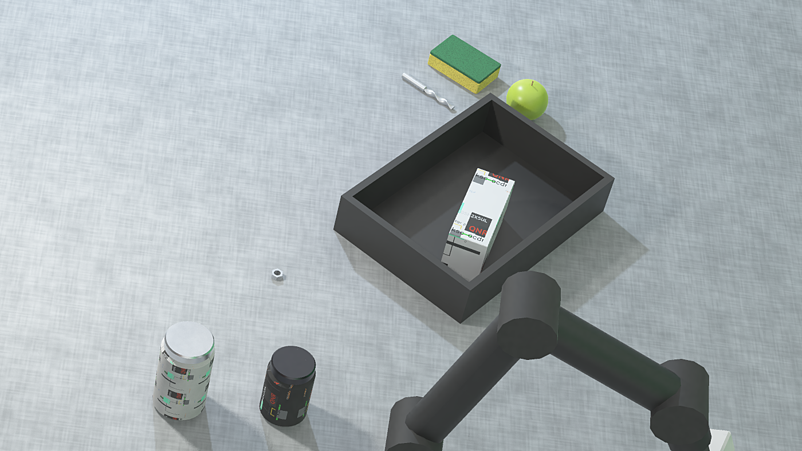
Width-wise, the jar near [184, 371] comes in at 0.07 metres.
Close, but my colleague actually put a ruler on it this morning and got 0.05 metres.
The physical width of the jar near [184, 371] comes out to 0.05 metres.
